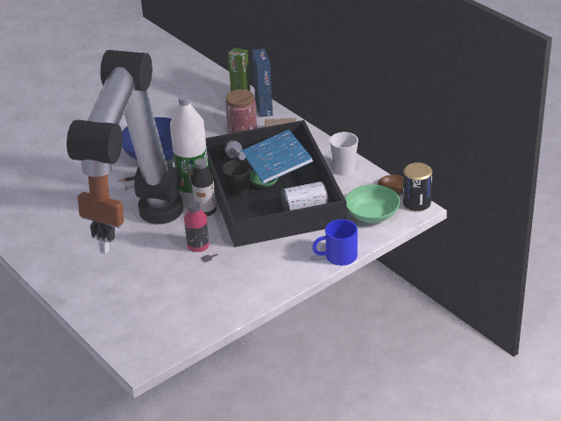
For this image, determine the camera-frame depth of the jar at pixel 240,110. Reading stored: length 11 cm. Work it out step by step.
True size ≈ 11.0 cm (your figure)
Edge pixels: (239, 89), (242, 130)
Size in the image = sqrt((242 - 239)^2 + (130 - 89)^2) = 41 px
Focal length ≈ 1200 px
Depth = focal length * true size / size in the image = 1200 * 11.0 / 41 = 322.0 cm
